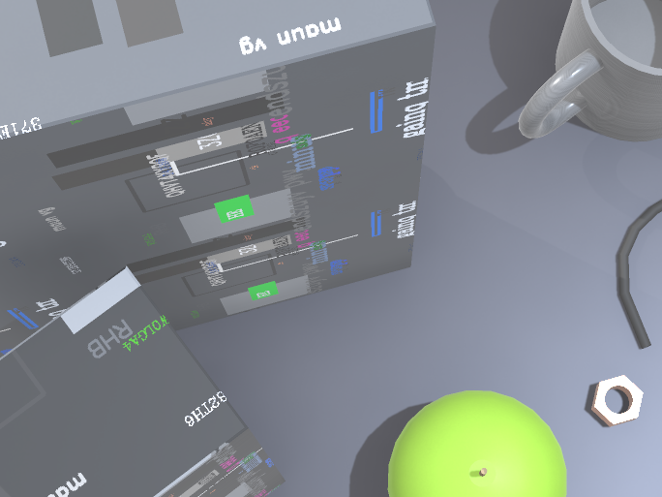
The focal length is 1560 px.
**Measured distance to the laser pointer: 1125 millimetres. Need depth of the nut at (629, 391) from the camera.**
Seen from the camera, the nut at (629, 391) lies at a depth of 675 millimetres.

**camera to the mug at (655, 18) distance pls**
The mug at (655, 18) sits 718 millimetres from the camera.

